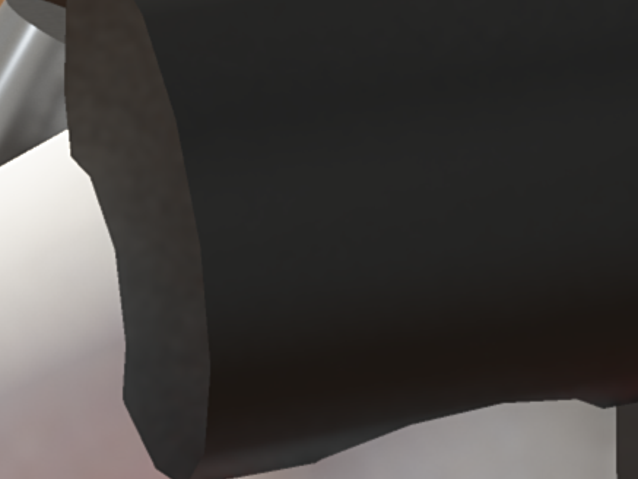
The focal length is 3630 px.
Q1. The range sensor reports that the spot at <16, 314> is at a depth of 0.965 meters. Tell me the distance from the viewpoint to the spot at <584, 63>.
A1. 0.868 meters

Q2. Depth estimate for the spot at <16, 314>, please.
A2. 0.965 meters

